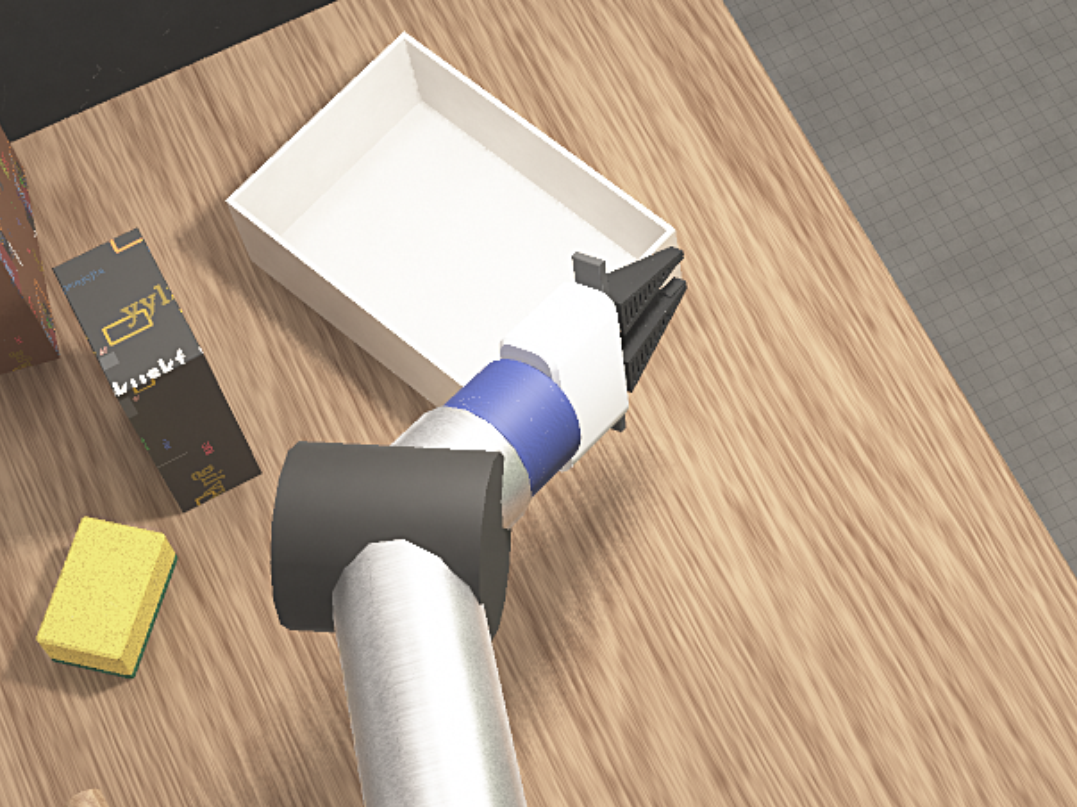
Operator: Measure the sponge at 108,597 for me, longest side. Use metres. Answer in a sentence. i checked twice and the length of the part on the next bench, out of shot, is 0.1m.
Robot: Along its longest axis, the sponge at 108,597 measures 0.1m.
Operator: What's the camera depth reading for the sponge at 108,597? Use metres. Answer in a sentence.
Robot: The sponge at 108,597 is at a depth of 1.7m.
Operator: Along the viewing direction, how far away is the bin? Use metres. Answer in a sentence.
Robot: The range from the camera to the bin is 1.8m.
